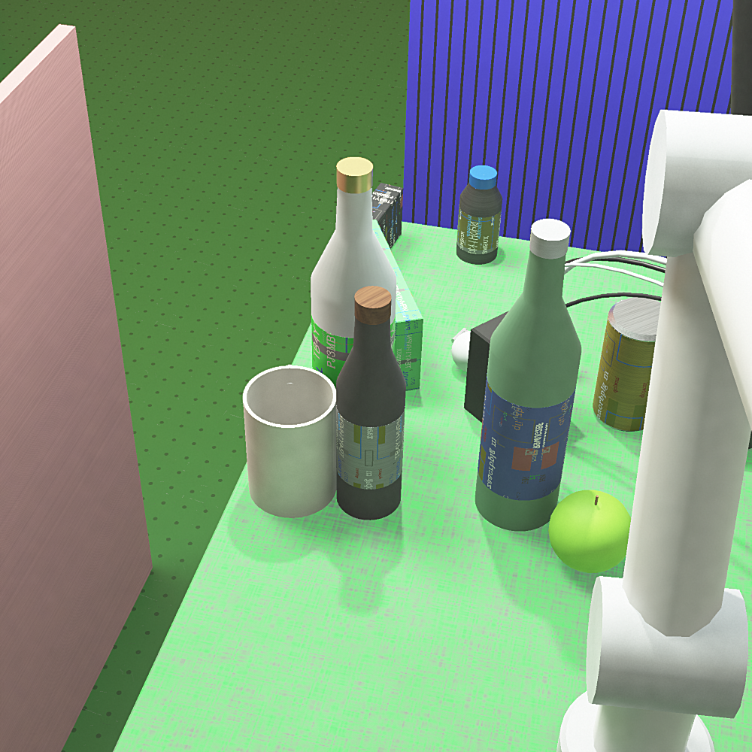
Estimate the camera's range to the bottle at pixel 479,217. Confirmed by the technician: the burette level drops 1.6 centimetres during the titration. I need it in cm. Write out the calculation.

Real size ≈ 4.6 cm
Edges: (459, 213), (500, 216)
Size in the image = √((500 − 459)² + (216 − 213)²) = 41 px
Focal length ≈ 1270 px
Depth = focal length × real size / size in the image = 1270 × 4.6 / 41 = 142.5 cm
